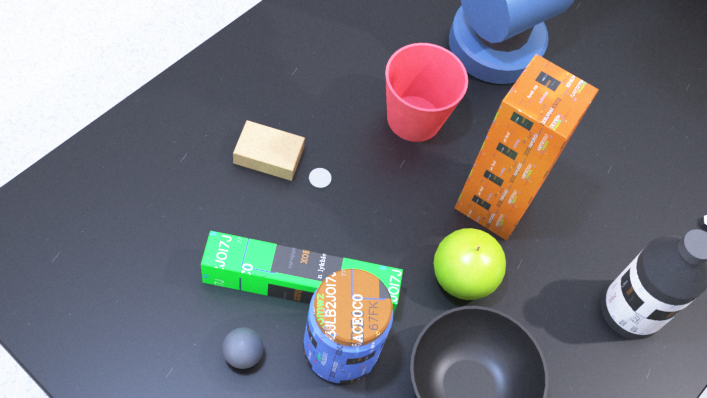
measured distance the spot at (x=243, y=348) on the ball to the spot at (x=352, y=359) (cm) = 11
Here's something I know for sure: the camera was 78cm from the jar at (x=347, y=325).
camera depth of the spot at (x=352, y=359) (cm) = 80.8
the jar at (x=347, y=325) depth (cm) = 78
